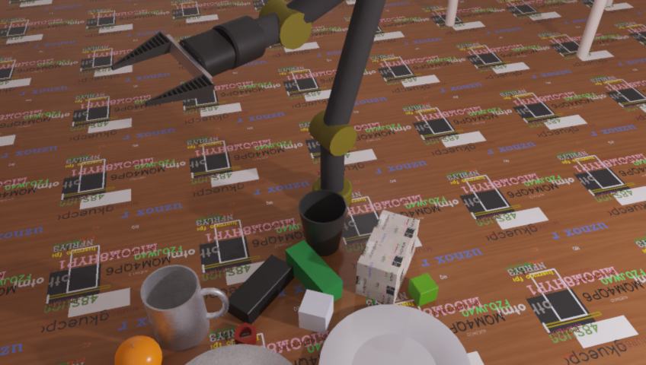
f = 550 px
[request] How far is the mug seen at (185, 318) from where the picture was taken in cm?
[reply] 78.3 cm
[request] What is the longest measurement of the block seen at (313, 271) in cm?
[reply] 11.7 cm
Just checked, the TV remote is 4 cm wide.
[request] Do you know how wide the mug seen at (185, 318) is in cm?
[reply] 12.5 cm
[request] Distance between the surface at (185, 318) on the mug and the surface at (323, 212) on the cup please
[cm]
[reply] 31.3 cm
